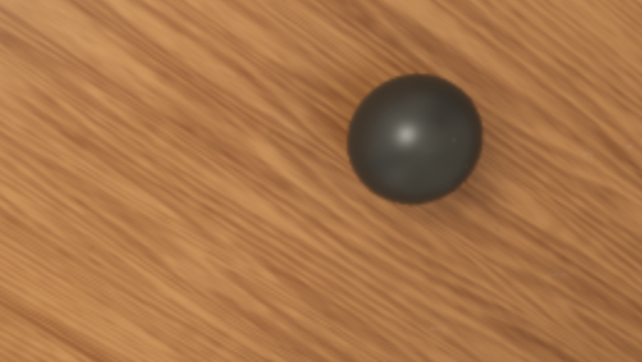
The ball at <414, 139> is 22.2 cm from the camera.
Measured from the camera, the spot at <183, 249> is 25.5 cm away.
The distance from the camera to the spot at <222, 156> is 24.9 cm.
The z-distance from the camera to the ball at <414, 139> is 22.2 cm.
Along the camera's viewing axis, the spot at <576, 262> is 28 cm out.
